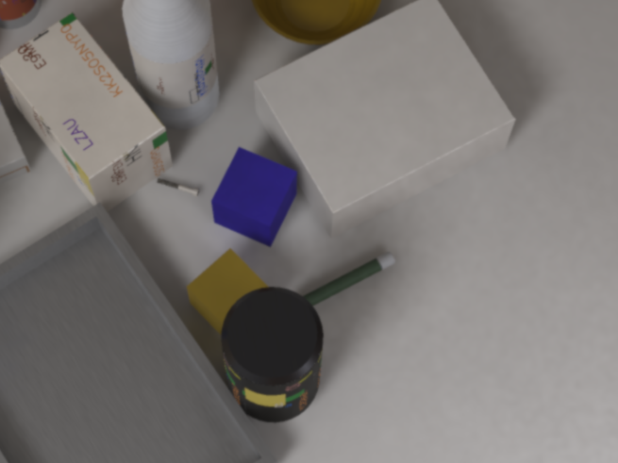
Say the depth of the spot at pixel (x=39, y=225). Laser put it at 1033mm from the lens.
1033mm
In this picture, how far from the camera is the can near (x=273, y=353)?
887mm
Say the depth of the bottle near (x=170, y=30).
924mm
